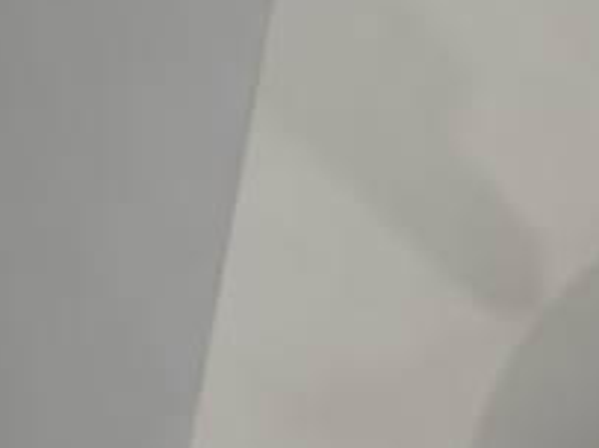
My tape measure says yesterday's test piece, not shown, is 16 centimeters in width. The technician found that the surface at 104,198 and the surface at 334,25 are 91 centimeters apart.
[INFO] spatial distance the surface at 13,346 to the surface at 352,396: 100 centimeters
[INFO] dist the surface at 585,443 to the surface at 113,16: 90 centimeters
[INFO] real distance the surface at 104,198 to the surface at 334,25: 91 centimeters
